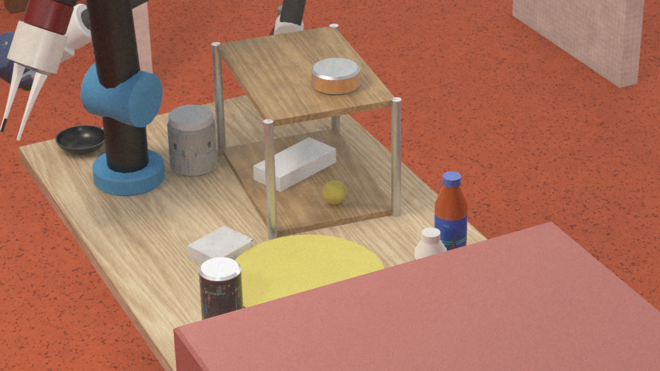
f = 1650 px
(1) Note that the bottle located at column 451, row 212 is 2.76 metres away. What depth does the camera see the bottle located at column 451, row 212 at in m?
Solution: 2.76
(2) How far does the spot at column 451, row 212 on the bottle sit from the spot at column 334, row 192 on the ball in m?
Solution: 0.29
